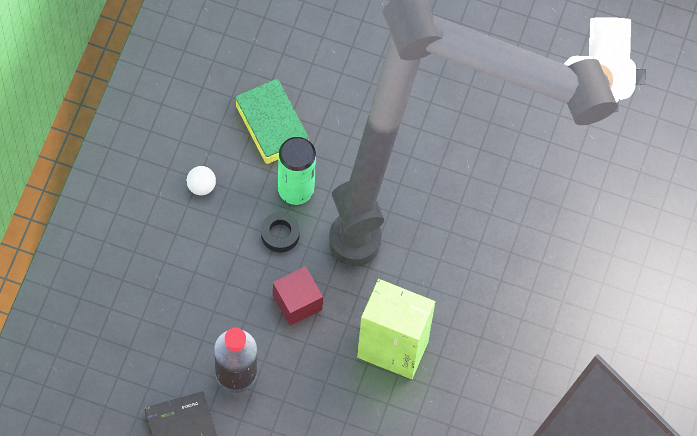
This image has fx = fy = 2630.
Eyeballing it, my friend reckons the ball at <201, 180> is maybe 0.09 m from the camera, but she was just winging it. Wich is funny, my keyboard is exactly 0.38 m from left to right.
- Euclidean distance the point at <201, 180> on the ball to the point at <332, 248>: 0.22 m.
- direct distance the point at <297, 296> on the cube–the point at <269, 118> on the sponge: 0.29 m.
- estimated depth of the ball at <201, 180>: 3.83 m.
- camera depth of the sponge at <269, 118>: 3.88 m.
